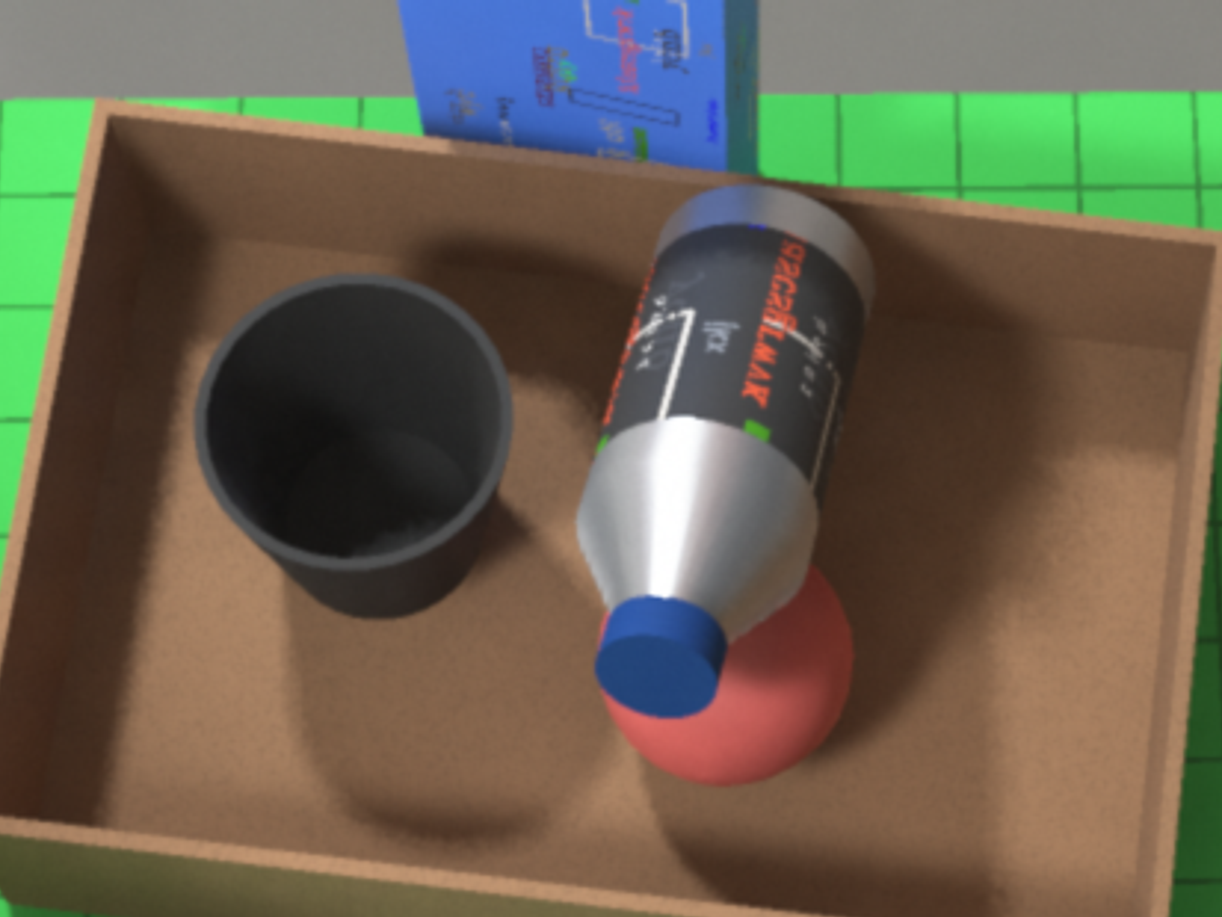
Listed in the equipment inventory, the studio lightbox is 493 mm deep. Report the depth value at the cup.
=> Roughly 1055 mm.
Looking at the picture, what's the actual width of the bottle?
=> Roughly 56 mm.
